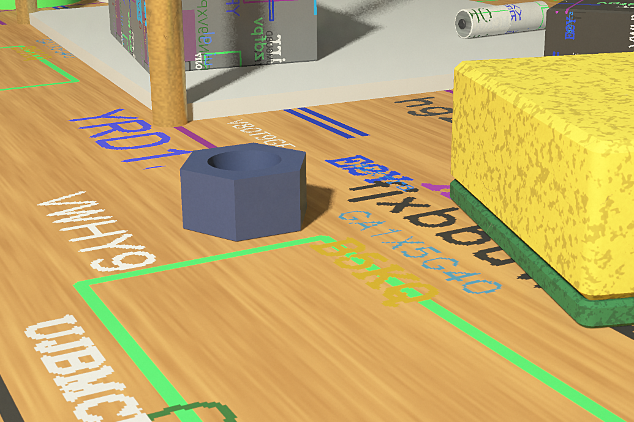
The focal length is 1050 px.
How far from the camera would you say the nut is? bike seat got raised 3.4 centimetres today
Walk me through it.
Actual size ≈ 3.3 cm
Opposite edges: (181, 193), (306, 191)
Apparent size = √((306 − 181)² + (193 − 191)²) = 125 px
Distance = focal length × actual size / apparent size = 1050 × 3.3 / 125 = 27.7 cm
